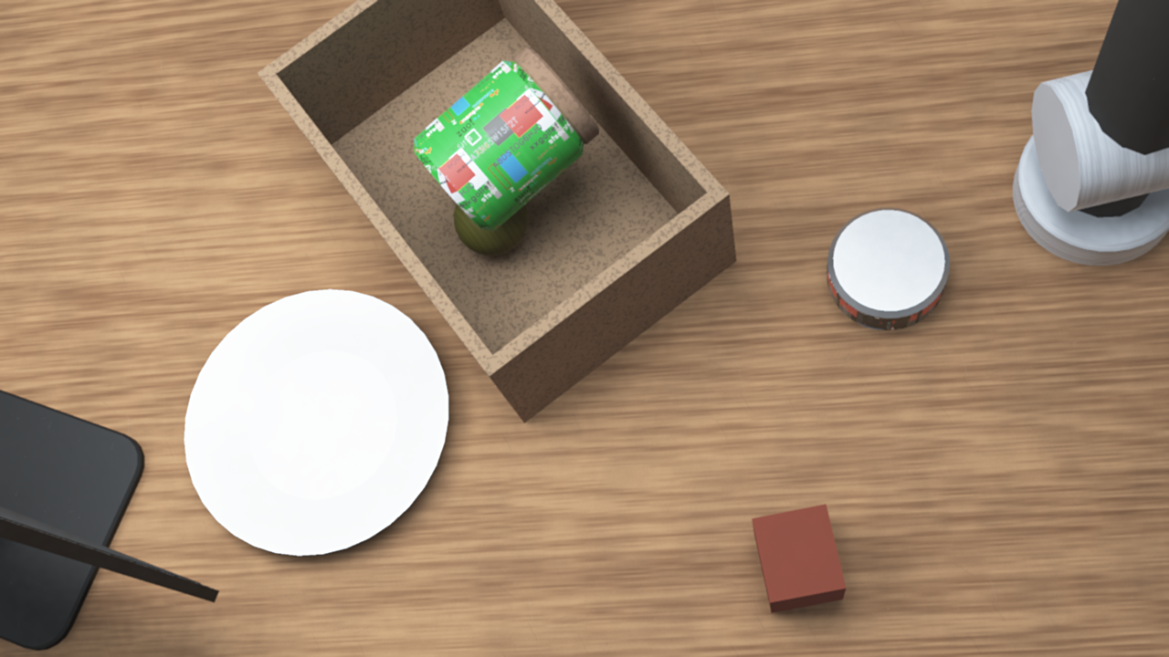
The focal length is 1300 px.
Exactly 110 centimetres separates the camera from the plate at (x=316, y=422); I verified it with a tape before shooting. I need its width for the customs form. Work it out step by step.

Distance from the camera = 110.0 cm (as stated)
Endpoints: (218, 520), (414, 324)
Size in pixels = √((414 − 218)² + (520 − 324)²) = 277 px
Actual size = distance from the camera × size in pixels ÷ focal length = 110.0 × 277 ÷ 1300 = 23.4 cm
